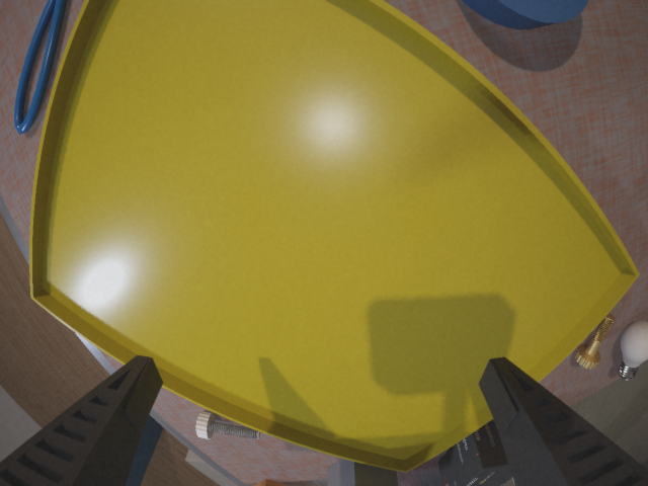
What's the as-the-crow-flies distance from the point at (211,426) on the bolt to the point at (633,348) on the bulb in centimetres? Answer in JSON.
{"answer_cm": 29}
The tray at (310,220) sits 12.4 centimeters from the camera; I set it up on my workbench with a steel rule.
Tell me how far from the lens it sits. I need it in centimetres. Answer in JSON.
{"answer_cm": 12.4}
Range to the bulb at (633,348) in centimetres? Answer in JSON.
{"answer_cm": 13.5}
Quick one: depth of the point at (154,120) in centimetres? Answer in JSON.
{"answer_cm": 10.8}
